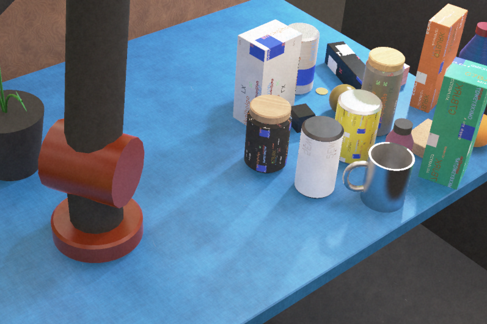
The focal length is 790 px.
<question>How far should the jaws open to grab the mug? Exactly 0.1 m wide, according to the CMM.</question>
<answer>You said it's 0.1 m.</answer>
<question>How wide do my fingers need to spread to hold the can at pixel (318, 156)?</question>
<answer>0.06 m</answer>
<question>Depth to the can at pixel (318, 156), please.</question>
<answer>It's 1.21 m away.</answer>
